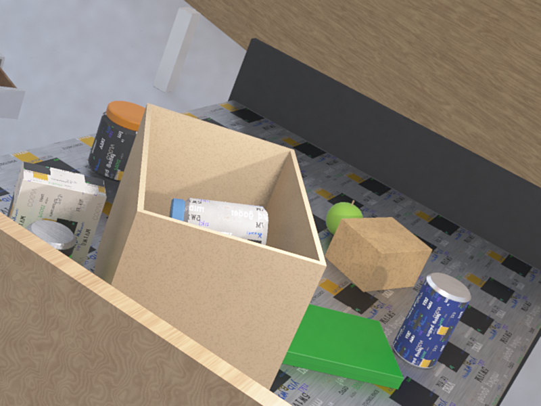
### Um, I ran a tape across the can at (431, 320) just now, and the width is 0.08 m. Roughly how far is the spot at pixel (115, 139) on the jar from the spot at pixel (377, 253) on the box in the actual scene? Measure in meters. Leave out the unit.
0.54

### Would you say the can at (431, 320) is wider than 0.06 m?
yep

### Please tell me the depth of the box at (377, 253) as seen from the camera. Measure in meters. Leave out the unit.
1.73

